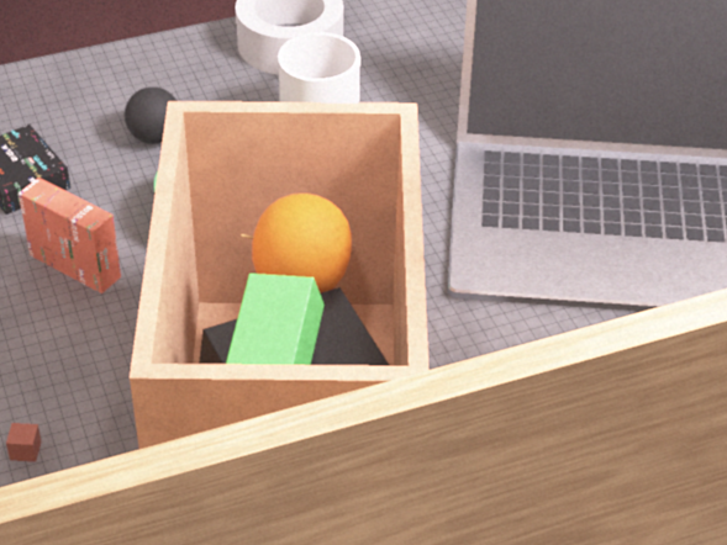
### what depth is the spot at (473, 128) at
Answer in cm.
153.4 cm

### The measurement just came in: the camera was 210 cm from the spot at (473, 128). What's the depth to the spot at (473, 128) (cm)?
210 cm

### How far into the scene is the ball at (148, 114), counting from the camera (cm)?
206.7 cm

